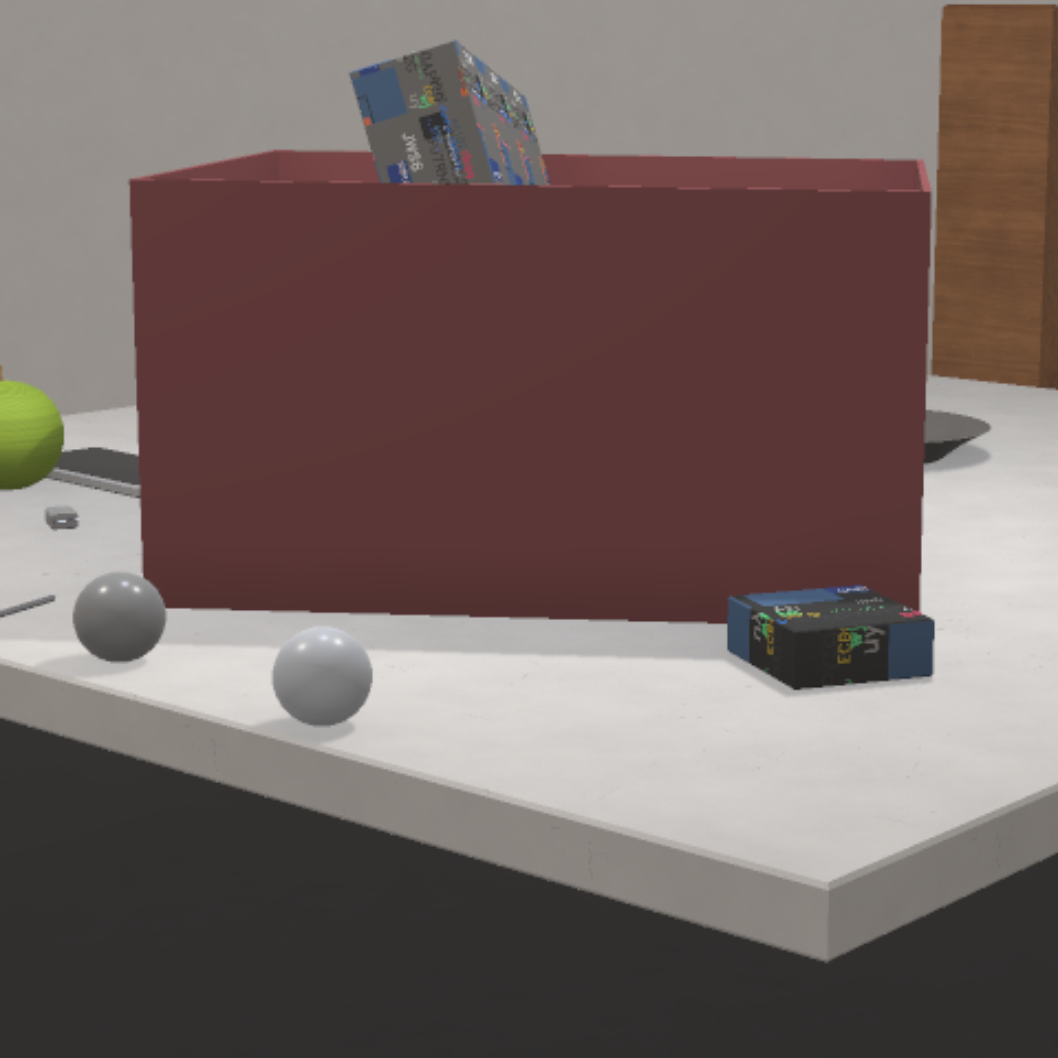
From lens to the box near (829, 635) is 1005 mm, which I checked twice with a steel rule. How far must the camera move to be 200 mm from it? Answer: 805 mm
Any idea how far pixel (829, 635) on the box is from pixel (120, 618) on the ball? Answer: 287 mm
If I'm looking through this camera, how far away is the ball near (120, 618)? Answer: 1015 mm
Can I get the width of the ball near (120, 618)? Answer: 36 mm
